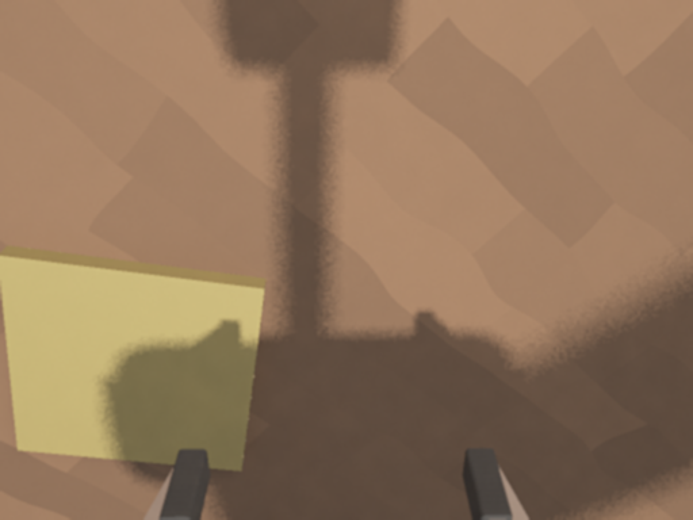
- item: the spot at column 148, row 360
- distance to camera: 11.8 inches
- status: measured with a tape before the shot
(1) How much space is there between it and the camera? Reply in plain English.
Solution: The z-distance from the camera to the spot at column 148, row 360 is 11.8 inches.
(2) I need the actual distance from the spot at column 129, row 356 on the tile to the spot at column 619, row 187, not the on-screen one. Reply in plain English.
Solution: From the spot at column 129, row 356 on the tile to the spot at column 619, row 187 it is 9.3 inches.
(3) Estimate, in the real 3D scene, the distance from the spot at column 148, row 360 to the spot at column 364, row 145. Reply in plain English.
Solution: The direct distance between the spot at column 148, row 360 and the spot at column 364, row 145 works out to 5.7 inches.
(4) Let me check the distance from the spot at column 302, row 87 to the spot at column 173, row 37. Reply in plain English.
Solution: From the spot at column 302, row 87 to the spot at column 173, row 37 it is 2 inches.
